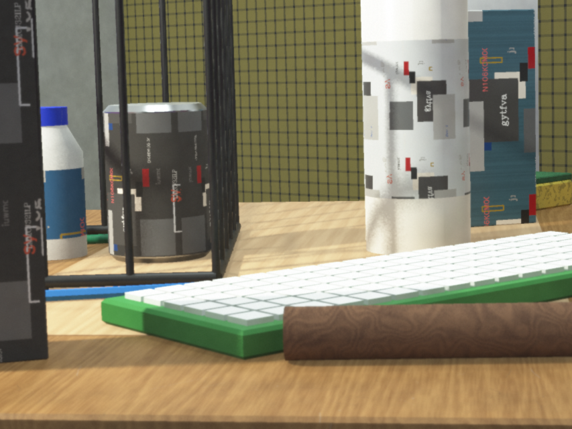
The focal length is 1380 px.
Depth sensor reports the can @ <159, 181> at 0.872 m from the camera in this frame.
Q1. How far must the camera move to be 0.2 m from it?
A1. That would be 0.672 m.

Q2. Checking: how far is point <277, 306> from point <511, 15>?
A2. It comes to 0.461 m.

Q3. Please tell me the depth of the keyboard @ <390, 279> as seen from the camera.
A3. It's 0.693 m away.

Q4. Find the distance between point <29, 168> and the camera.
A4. The depth is 0.592 m.

